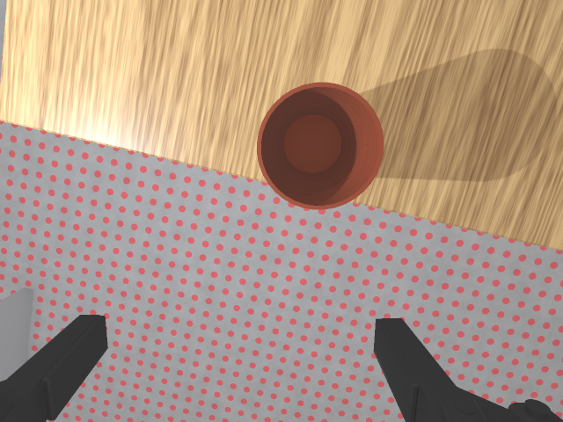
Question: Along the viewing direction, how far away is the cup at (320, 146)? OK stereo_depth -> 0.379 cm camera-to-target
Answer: About 0.379 m, going by the photo. Is 0.379 cm a typo?

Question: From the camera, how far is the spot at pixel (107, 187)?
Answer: Around 1.298 m

